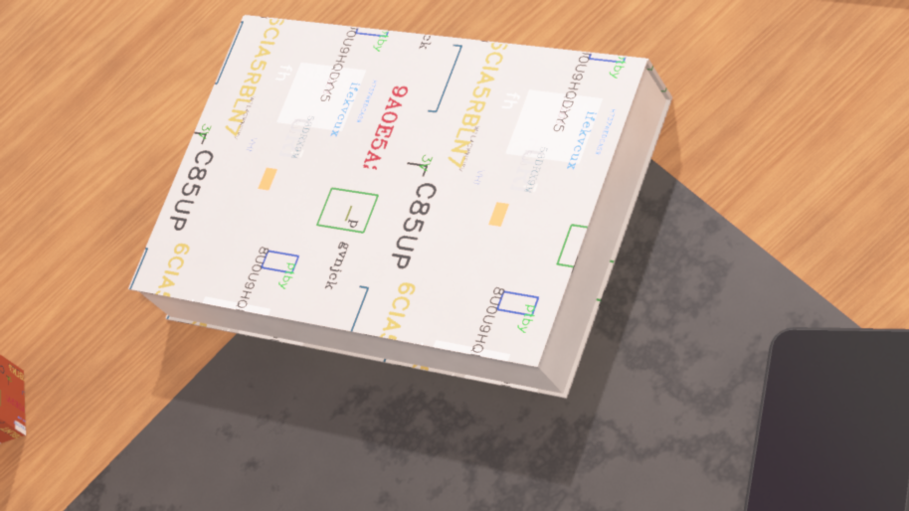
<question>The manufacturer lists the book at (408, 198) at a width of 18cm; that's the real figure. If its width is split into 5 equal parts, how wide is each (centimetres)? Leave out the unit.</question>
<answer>3.6</answer>
